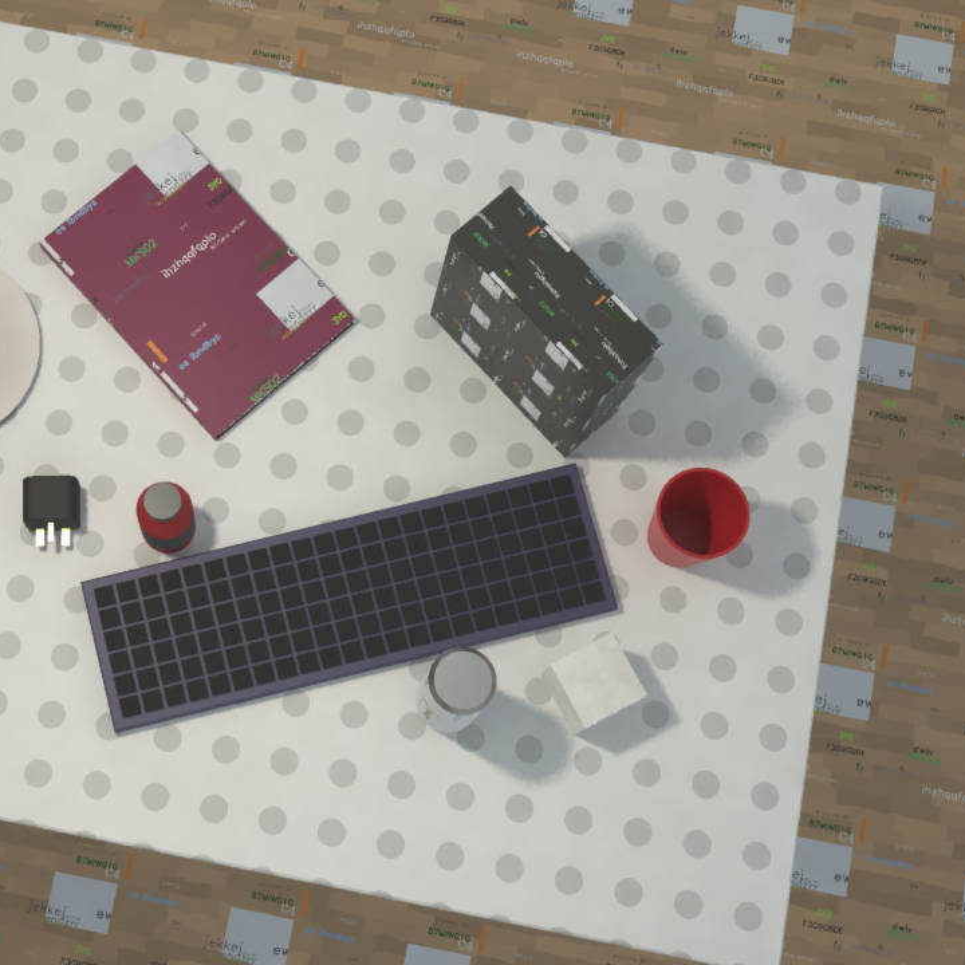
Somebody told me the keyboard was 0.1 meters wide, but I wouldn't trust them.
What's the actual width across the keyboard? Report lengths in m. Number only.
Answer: 0.13
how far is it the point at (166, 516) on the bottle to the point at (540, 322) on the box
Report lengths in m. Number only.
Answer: 0.33
